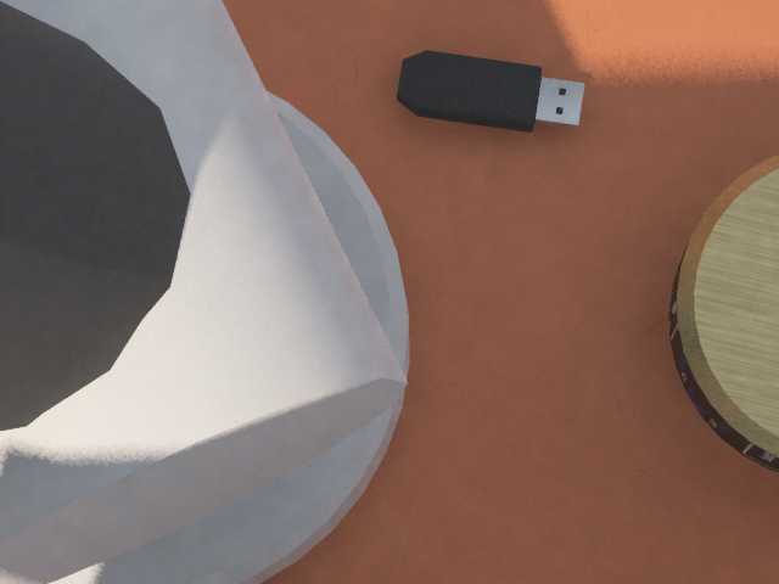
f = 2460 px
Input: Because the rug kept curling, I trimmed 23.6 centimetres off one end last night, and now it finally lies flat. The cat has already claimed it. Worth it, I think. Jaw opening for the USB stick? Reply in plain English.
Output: I'd estimate 1.8 centimetres.
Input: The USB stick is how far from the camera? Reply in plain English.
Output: Its depth is about 65.7 centimetres.
